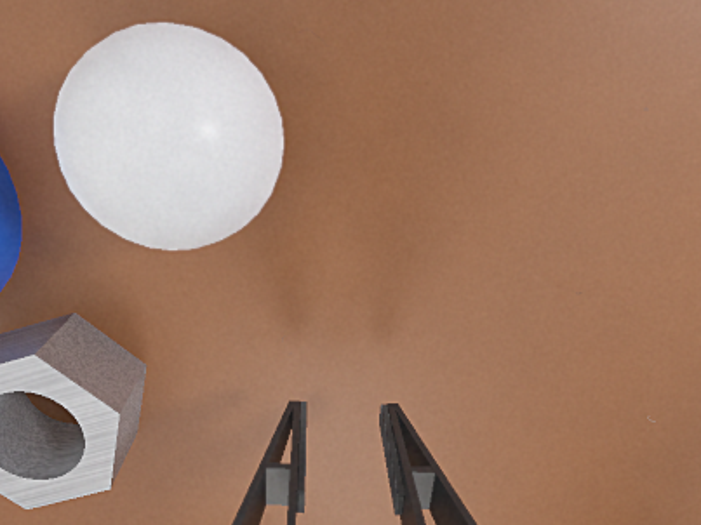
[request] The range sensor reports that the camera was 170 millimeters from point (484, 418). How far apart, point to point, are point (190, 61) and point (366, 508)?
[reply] 153 millimeters
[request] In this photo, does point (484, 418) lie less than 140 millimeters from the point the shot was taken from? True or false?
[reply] false
